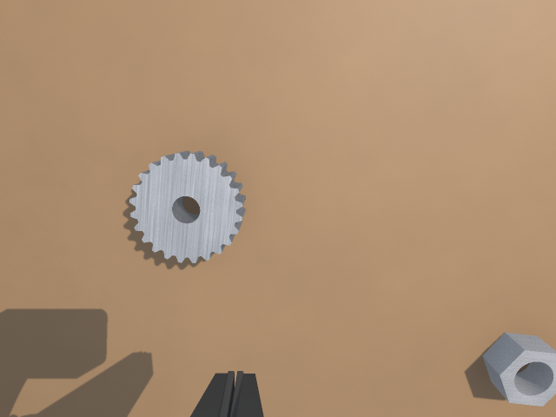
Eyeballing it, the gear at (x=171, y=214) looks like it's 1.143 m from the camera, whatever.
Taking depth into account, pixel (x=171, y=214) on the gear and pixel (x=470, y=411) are 0.208 m apart.
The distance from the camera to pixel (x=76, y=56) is 0.173 m.
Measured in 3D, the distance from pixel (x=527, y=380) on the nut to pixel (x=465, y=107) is 0.156 m.
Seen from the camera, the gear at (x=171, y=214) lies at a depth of 0.17 m.
